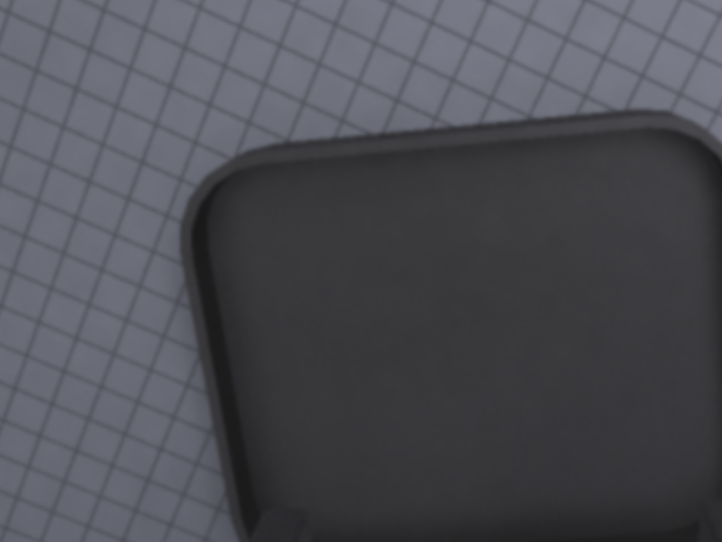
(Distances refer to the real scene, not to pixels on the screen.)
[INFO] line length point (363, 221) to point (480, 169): 28 mm.
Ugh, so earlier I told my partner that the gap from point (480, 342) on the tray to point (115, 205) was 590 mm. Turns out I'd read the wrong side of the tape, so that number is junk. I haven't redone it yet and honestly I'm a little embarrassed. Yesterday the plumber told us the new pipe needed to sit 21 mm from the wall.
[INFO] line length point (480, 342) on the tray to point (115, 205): 87 mm.
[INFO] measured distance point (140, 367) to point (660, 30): 141 mm.
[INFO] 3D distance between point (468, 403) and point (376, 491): 32 mm.
